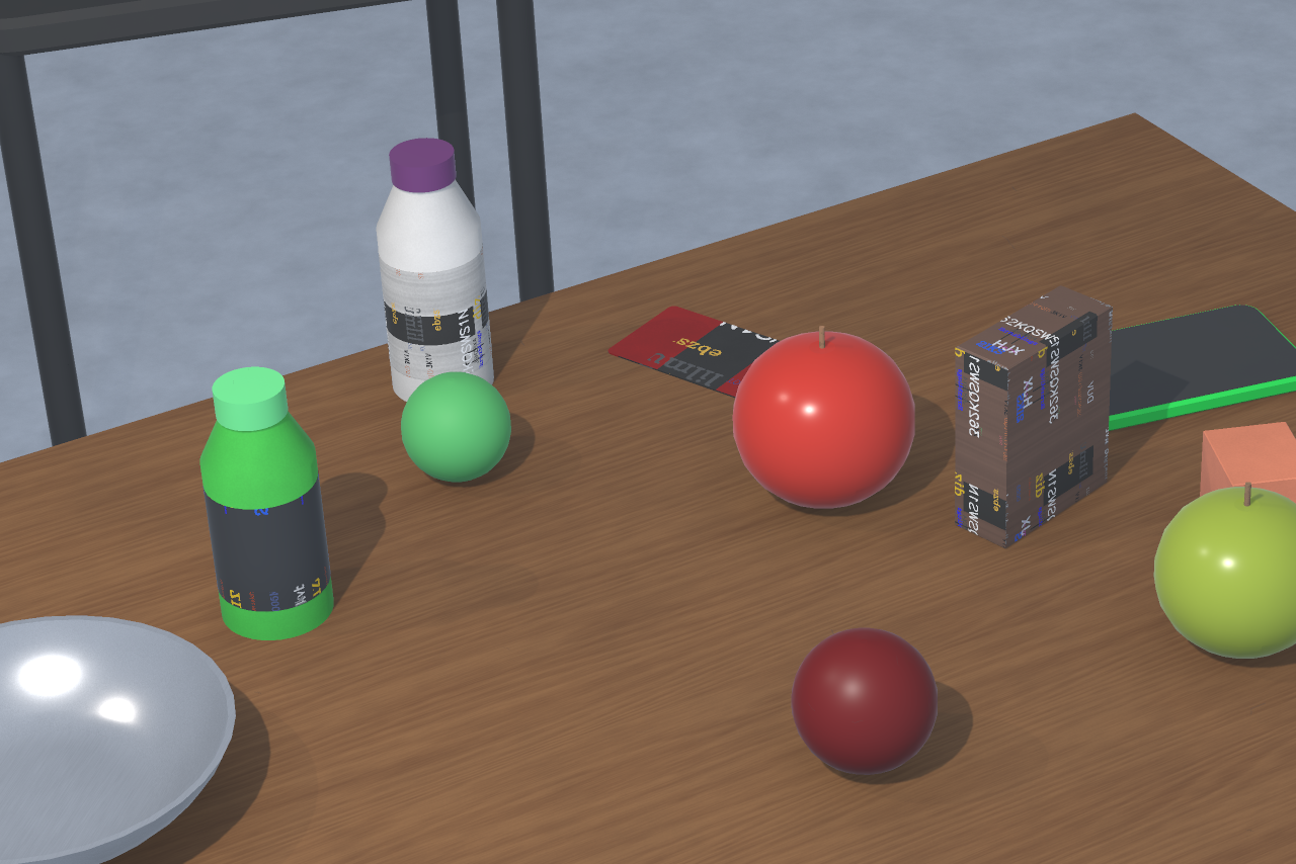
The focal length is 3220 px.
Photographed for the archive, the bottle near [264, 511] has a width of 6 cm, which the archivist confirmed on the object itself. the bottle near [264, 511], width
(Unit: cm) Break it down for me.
True size ≈ 6.0 cm (your figure)
Answer: 6.0 cm
